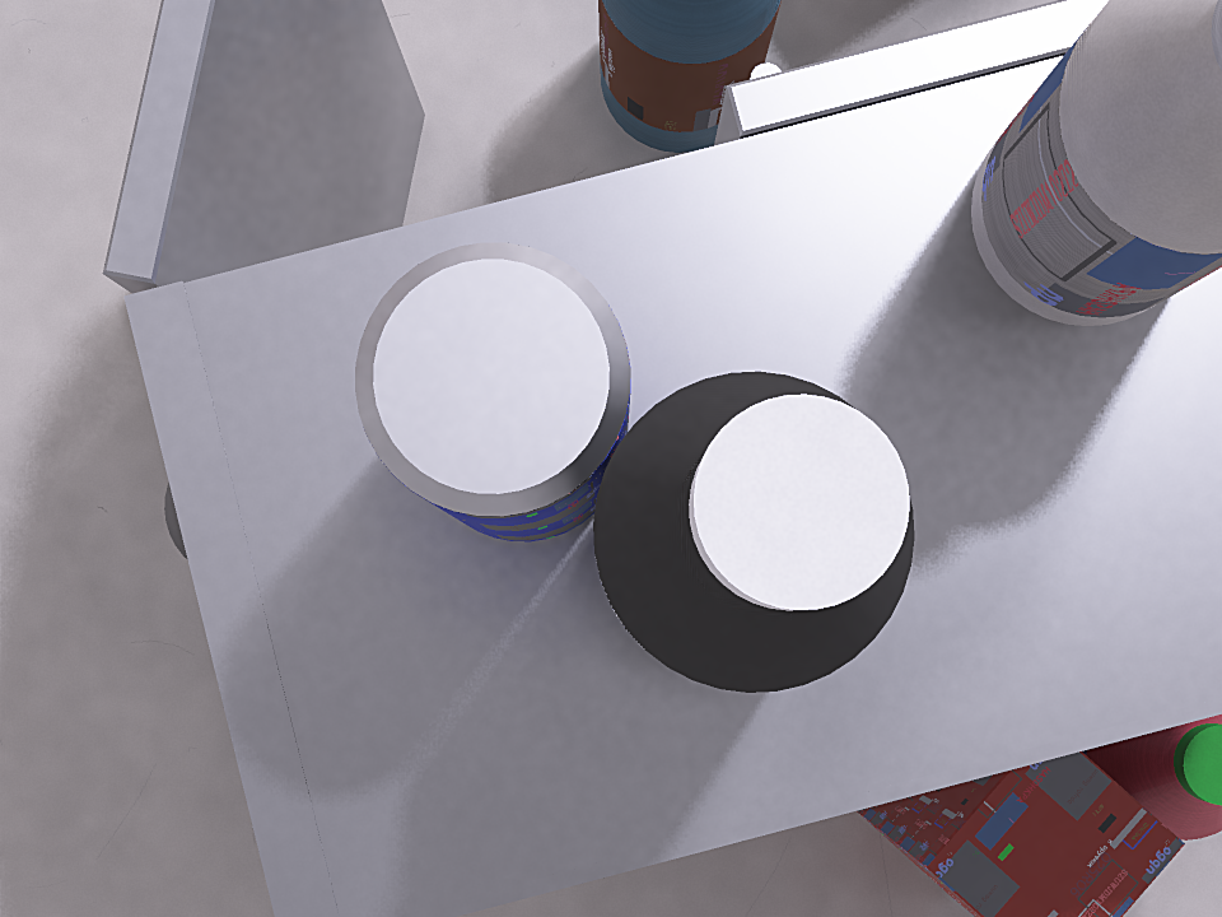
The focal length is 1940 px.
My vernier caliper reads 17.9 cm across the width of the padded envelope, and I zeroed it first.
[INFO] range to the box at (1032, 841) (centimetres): 68.6
